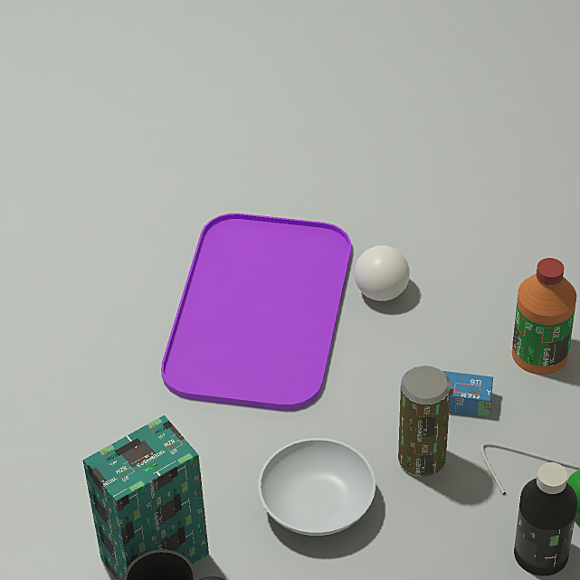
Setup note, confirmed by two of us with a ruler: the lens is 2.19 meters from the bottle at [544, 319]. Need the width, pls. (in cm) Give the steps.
Depth = 219.0 cm (given)
Opposite edges: (515, 313), (573, 319)
Apparent size = √((573 - 515)² + (319 - 313)²) = 58 px
Focal length ≈ 1720 px
Real size = depth × apparent size / focal length = 219.0 × 58 / 1720 = 7.4 cm
